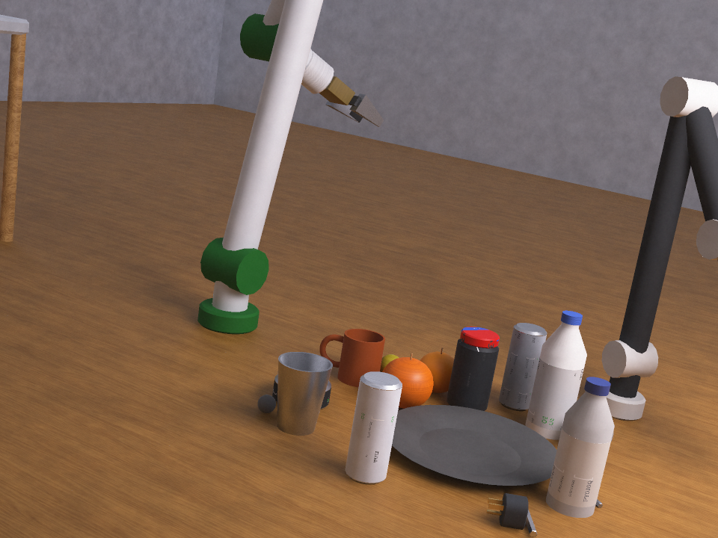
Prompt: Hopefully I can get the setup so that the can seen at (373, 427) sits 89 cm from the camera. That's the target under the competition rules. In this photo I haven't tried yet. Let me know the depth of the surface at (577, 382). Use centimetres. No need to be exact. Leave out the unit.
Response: 139

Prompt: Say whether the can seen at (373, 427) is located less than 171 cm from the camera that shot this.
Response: Yep.

